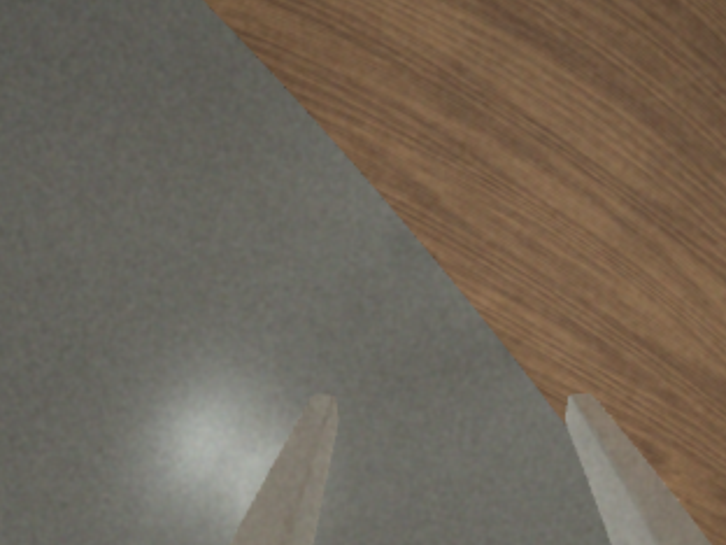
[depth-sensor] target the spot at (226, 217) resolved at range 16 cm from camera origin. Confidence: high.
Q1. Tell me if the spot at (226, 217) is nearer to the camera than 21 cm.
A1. Yes.

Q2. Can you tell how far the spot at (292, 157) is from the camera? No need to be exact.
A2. 15 cm.

